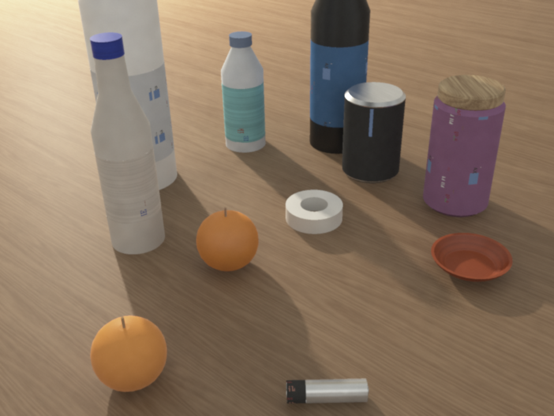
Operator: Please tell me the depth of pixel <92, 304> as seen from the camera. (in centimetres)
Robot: Approximately 63.5 centimetres
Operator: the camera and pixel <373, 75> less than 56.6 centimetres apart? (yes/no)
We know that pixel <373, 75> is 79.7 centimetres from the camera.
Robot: No
